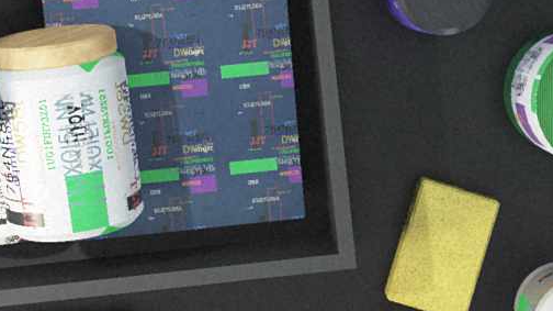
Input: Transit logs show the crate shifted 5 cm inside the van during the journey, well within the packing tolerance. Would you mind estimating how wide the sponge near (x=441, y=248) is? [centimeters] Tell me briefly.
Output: The sponge near (x=441, y=248): about 6 cm.
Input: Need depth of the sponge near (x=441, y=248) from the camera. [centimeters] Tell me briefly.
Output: 140 cm, roughly.
